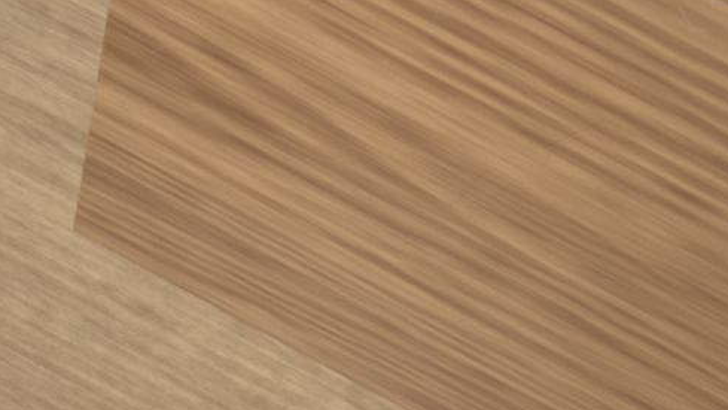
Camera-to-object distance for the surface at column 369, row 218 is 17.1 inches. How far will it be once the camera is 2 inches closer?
15.1 inches.
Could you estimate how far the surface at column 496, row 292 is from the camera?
17.4 inches.
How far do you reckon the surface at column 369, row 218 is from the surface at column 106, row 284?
62 inches.
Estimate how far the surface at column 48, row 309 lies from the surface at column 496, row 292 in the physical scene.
73.6 inches.
